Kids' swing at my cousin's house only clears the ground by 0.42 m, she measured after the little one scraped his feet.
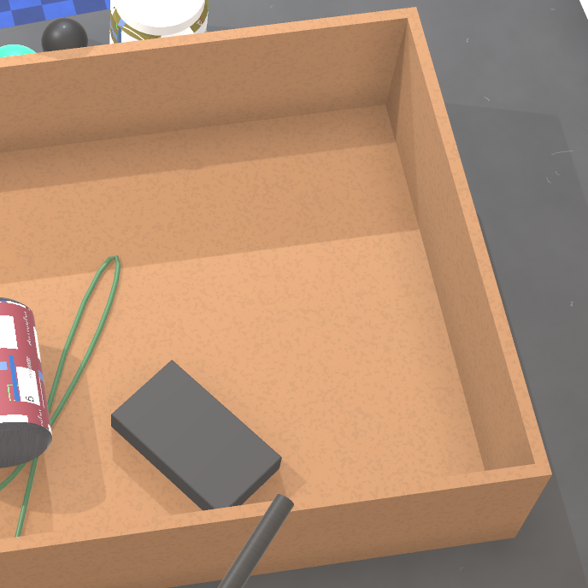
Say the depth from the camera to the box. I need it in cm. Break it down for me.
True span ≈ 6.9 cm
Edges: (164, 474), (226, 407)
Span in pixels = √((226 - 164)² + (474 - 407)²) = 91 px
Focal length ≈ 1750 px
Distance from the camera = focal length · true span / span in pixels = 1750 · 6.9 / 91 = 132.7 cm
